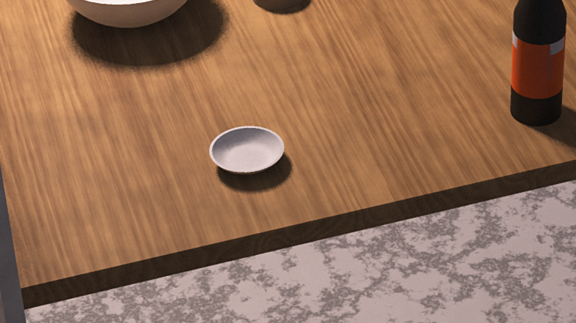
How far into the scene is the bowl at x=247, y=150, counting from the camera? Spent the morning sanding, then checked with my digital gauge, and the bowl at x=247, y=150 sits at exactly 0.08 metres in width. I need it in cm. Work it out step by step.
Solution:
True size: about 8.0 cm (from the question)
Edge pixels: (209, 150), (283, 150)
Size in the image = 283 - 209 = 74 px
Focal length: about 1820 px
Depth = focal length * true size / size in the image = 1820 * 8.0 / 74 = 196.8 cm
